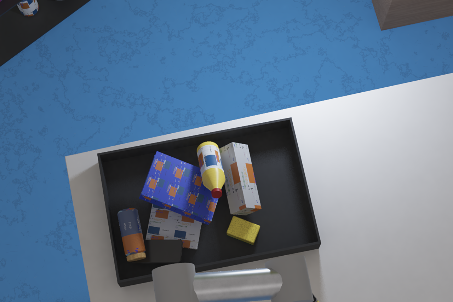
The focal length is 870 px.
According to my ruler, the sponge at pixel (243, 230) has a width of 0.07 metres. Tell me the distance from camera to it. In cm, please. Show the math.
Actual span ≈ 7.0 cm (as stated)
Endpoints: (239, 239), (246, 221)
Apparent span = √((246 − 239)² + (239 − 221)²) = 19 px
Distance from the camera = focal length × actual span ÷ apparent span = 870 × 7.0 ÷ 19 = 320.5 cm
